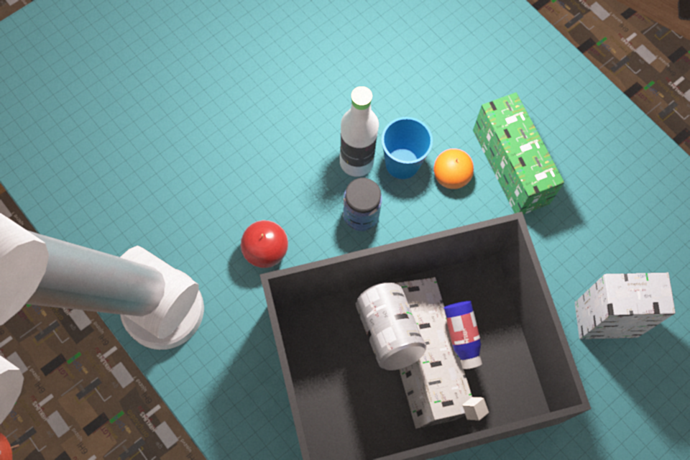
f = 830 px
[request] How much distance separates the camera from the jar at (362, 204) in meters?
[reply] about 1.324 m
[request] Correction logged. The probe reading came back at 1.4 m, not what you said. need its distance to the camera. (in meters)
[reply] 1.4 m
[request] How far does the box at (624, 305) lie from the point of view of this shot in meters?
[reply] about 1.277 m
